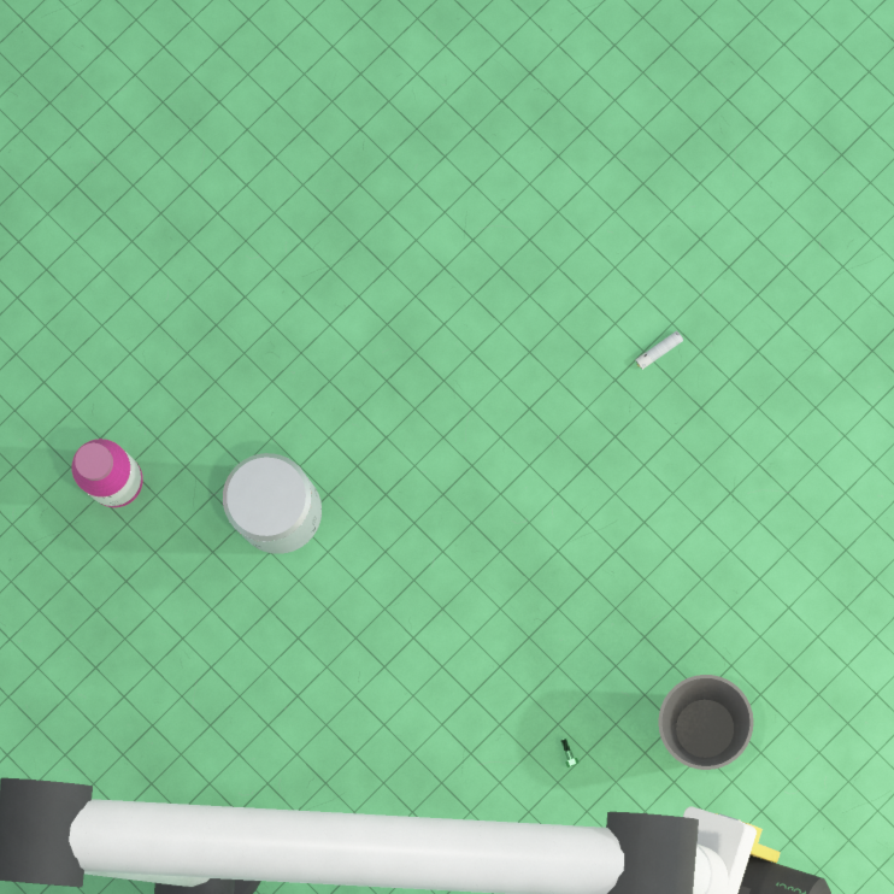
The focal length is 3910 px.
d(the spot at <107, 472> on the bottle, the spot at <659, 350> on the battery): 0.49 metres
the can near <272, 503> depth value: 3.26 metres
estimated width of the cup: 0.08 metres
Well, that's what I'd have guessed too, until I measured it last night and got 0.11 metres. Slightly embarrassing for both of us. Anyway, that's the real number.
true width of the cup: 0.11 metres
